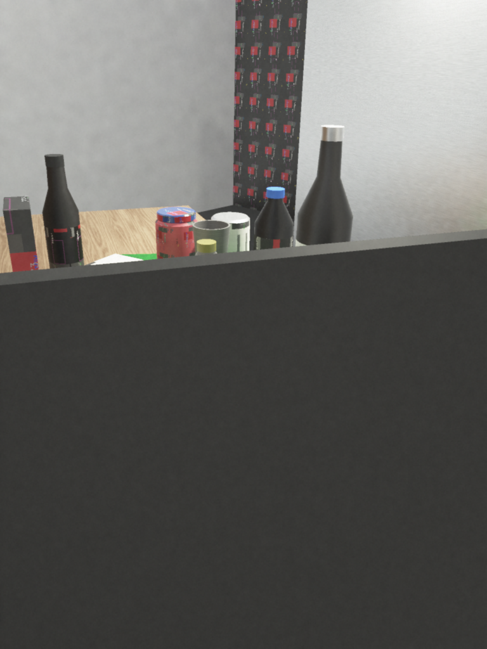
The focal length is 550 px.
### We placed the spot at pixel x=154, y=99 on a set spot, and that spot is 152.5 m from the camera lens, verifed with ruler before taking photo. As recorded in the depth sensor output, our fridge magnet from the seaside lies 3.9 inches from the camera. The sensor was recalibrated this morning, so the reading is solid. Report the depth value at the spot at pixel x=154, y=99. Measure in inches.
I think there's been a mix-up: it looks like 152.5 inches, not 152.5 m.

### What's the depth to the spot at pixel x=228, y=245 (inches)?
40.9 inches

